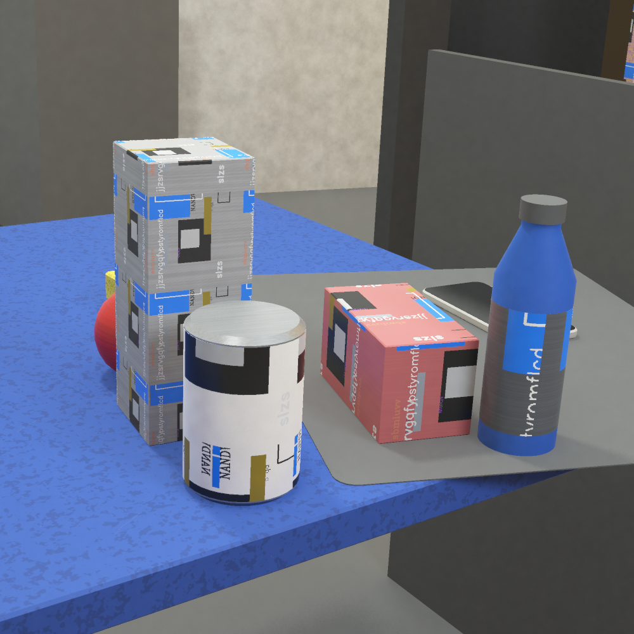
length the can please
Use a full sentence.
The span of the can along its longest direction is 12.6 cm.
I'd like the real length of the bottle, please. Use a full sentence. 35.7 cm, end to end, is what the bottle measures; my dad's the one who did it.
The longest visible dimension of the bottle is 35.7 cm.
